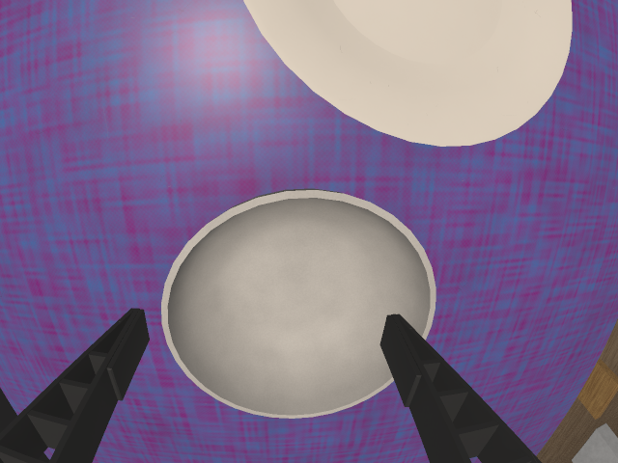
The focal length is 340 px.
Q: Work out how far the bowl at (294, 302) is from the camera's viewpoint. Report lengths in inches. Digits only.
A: 7.4
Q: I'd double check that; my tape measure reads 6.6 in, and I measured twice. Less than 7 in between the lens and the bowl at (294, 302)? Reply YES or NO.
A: YES
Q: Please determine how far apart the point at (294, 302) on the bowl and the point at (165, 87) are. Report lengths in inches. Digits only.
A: 4.6
